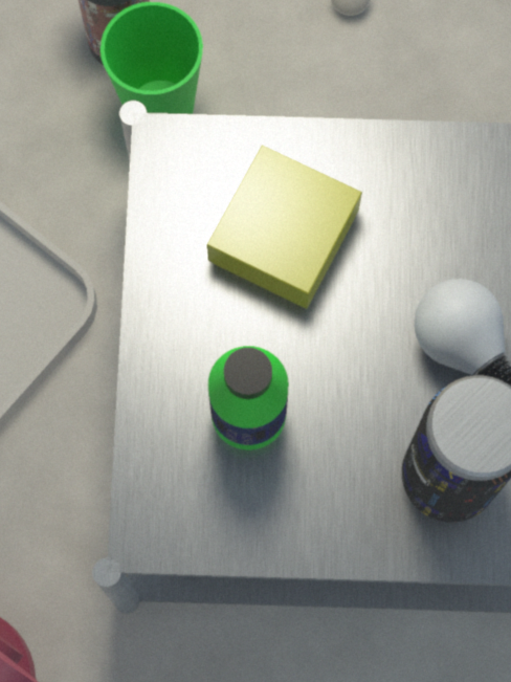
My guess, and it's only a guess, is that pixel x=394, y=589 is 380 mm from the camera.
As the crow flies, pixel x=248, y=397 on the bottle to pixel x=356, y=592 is 286 mm.
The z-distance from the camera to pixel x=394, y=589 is 1144 mm.
